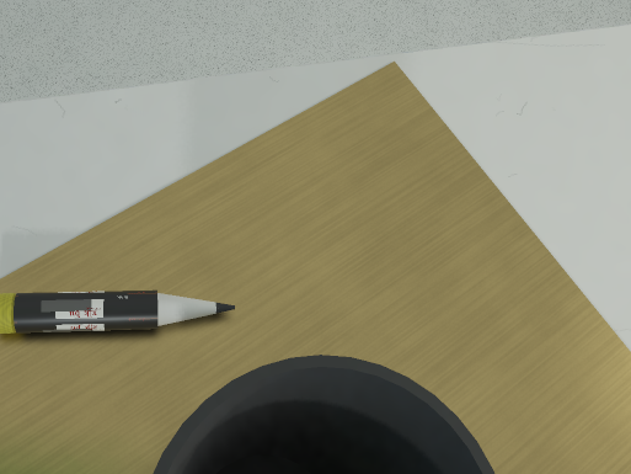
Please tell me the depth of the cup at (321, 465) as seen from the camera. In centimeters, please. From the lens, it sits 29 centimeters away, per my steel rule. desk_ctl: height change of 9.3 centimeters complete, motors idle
29 centimeters

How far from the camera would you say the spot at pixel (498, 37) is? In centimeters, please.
149.5 centimeters

